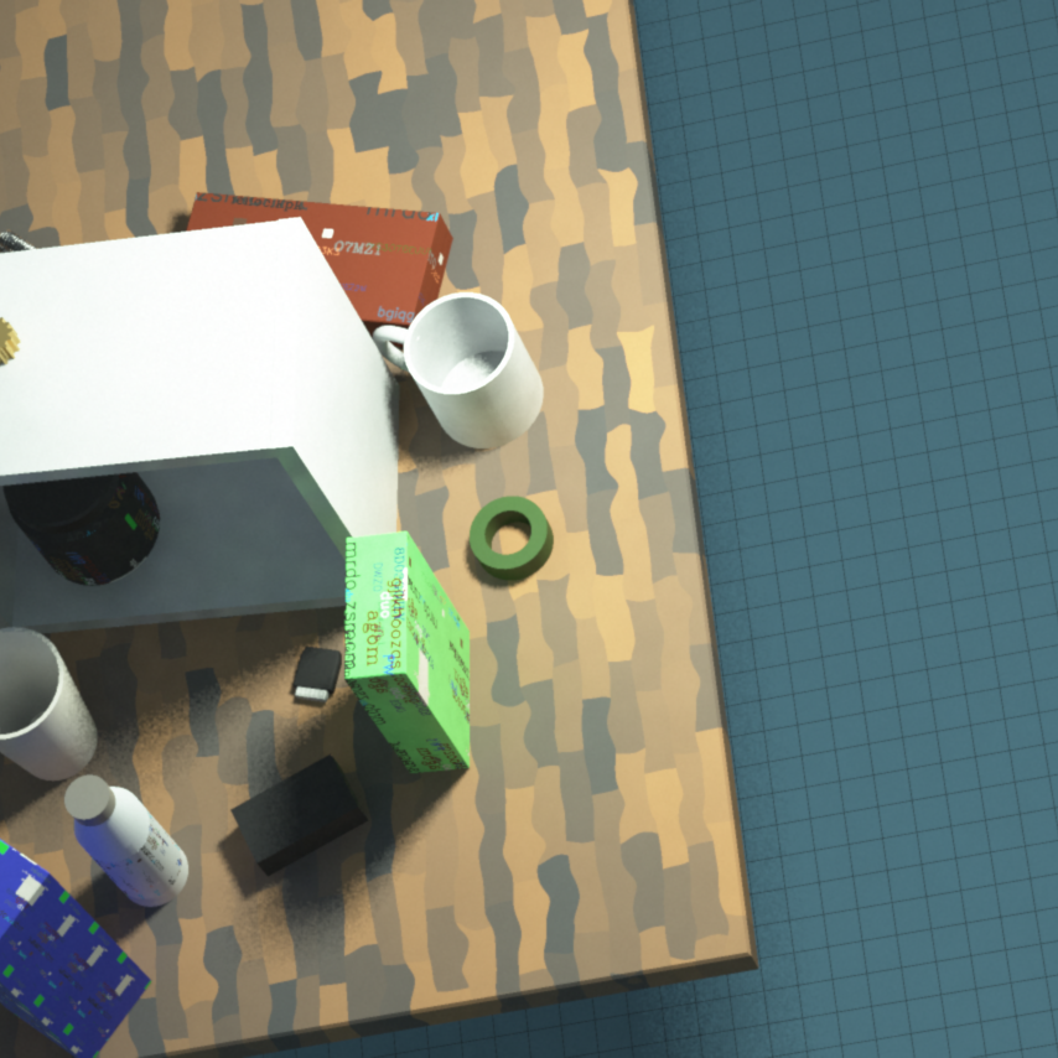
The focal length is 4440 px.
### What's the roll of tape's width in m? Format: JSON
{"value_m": 0.05}

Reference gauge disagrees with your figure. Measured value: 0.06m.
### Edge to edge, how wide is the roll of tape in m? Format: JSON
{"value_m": 0.06}

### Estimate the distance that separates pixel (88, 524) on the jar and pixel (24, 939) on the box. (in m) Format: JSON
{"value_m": 0.38}

